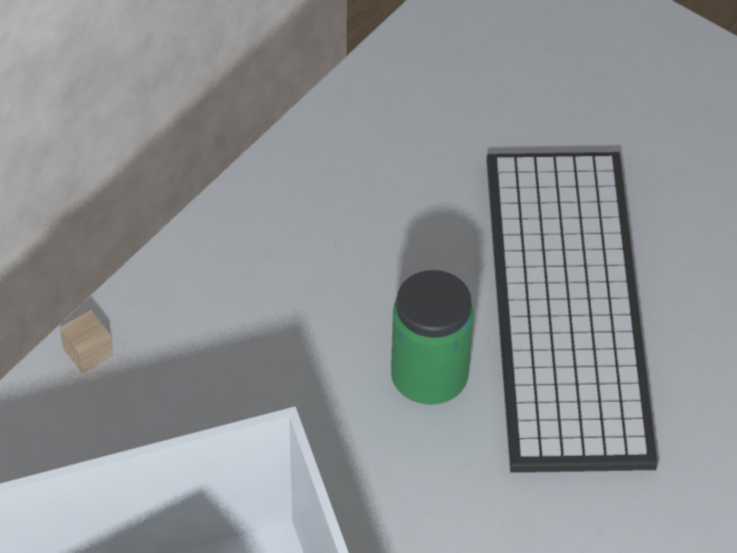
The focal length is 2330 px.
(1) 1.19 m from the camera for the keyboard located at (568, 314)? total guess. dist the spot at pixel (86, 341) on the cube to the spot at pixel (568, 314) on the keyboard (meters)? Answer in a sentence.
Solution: The distance is about 0.44 m.
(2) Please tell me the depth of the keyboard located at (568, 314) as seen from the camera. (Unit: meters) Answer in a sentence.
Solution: The camera is 2.15 m from the keyboard located at (568, 314).
